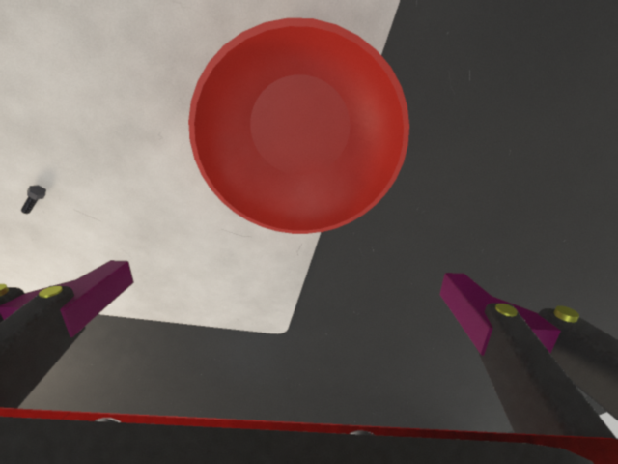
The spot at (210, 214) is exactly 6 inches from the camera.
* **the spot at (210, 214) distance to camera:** 6 inches.
